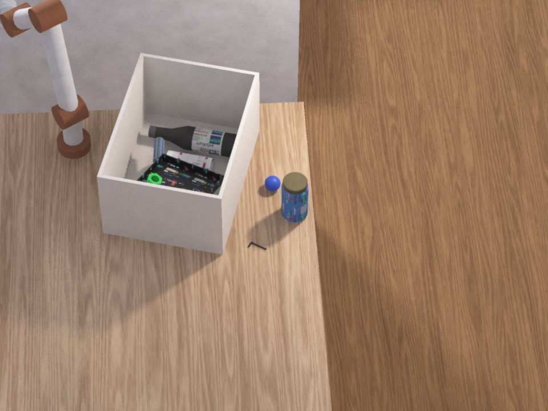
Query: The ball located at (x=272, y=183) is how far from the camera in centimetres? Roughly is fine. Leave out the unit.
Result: 471
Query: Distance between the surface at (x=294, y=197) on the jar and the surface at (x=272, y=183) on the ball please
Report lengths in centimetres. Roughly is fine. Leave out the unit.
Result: 13
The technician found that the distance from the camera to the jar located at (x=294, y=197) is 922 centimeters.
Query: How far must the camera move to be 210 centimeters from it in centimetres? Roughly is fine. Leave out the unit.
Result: 712
